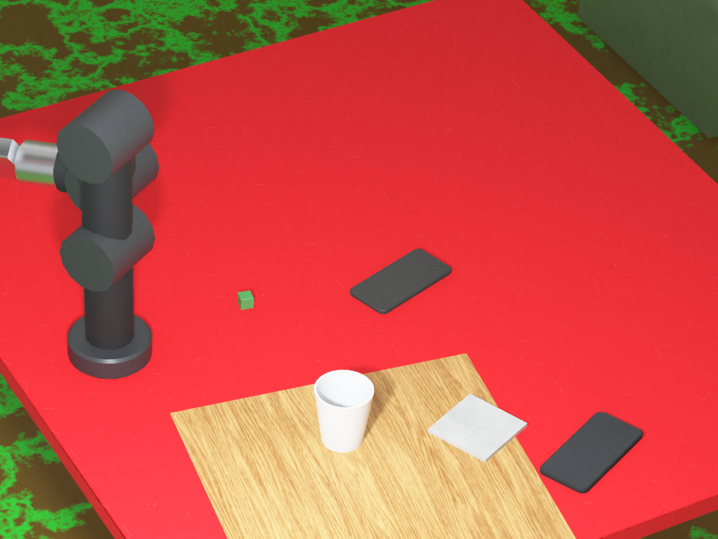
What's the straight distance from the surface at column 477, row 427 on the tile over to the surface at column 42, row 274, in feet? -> 2.3 ft
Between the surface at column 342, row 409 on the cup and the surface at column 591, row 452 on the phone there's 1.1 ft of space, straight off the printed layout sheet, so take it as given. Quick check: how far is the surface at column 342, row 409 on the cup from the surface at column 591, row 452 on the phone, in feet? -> 1.1 ft
